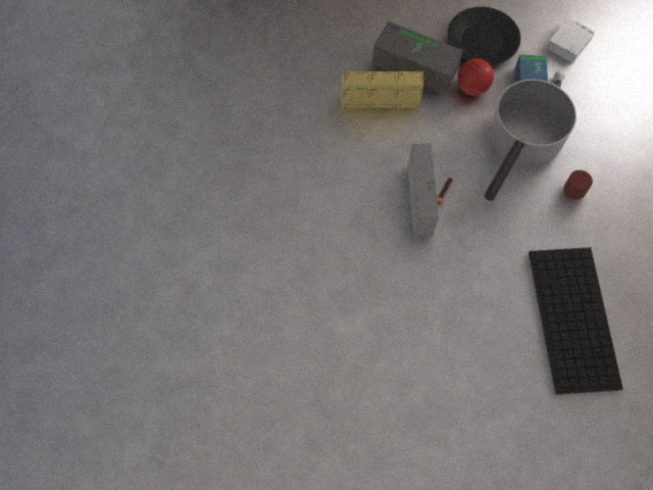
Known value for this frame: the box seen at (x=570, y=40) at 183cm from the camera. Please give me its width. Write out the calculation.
Depth ~ 183.0 cm (your figure)
Endpoints: (556, 31), (584, 47)
Span in the image = sqrt((584 - 556)**2 + (47 - 31)**2) = 32 px
Focal length ~ 760 px
True span = depth * span in the image / focal length = 183.0 * 32 / 760 = 7.7 cm
